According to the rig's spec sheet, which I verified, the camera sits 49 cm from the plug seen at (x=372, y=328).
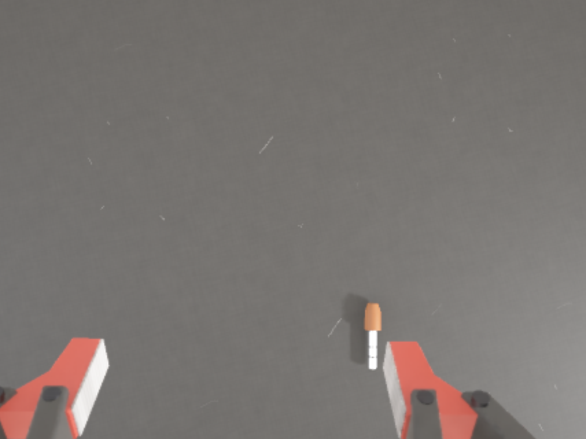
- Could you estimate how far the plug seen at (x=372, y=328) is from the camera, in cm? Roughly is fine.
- Depth: 49 cm.
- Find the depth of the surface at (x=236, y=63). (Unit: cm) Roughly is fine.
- That's 52 cm.
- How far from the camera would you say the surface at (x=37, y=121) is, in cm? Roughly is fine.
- The camera is 51 cm from the surface at (x=37, y=121).
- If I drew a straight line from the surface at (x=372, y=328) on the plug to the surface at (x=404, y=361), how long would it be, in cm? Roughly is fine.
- 31 cm
